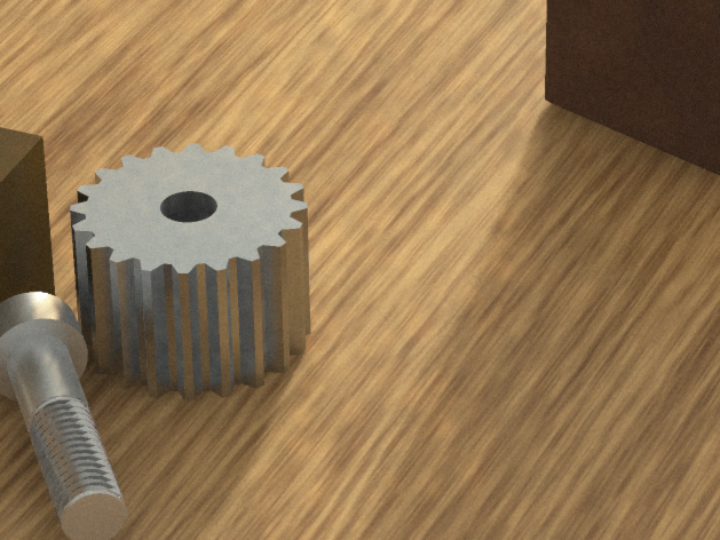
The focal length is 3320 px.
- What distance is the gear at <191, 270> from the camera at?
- 496 millimeters
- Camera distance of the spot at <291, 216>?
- 508 millimeters
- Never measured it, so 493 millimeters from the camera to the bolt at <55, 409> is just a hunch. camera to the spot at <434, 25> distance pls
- 602 millimeters
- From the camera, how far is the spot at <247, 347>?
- 507 millimeters
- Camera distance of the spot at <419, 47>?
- 595 millimeters
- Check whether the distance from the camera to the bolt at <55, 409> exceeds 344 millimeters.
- yes
